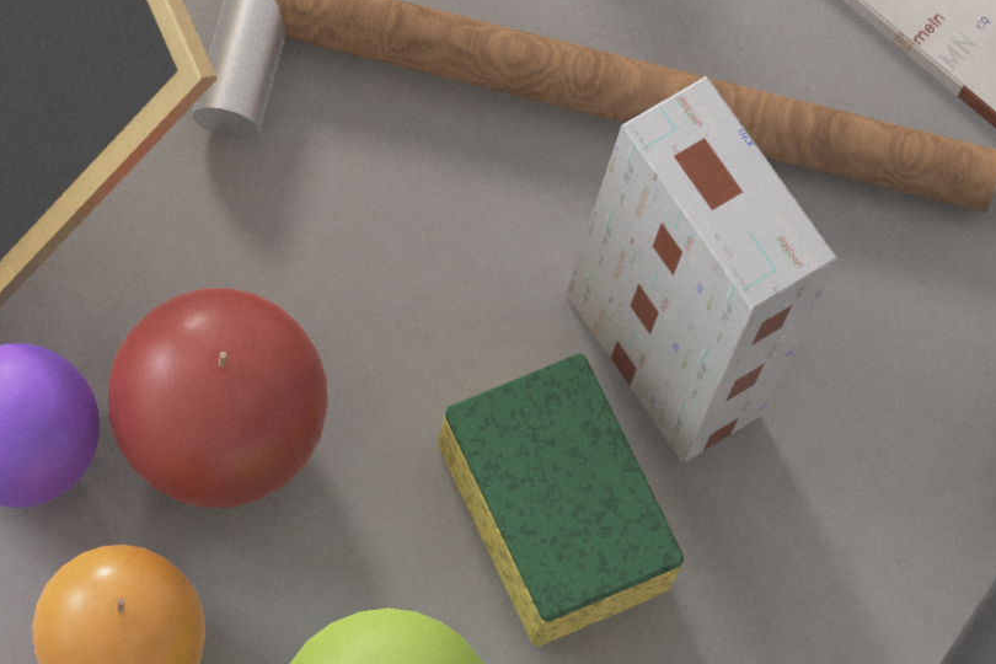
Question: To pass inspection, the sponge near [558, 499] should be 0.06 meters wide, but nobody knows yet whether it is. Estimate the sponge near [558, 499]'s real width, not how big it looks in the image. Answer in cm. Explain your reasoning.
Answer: Depth ~ 158.6 cm
Edges: (480, 535), (637, 461)
Span in pixels = sqrt((637 - 480)**2 + (535 - 461)**2) = 174 px
Focal length ~ 4260 px
Physical span = depth * span in pixels / focal length = 158.6 * 174 / 4260 = 6.5 cm
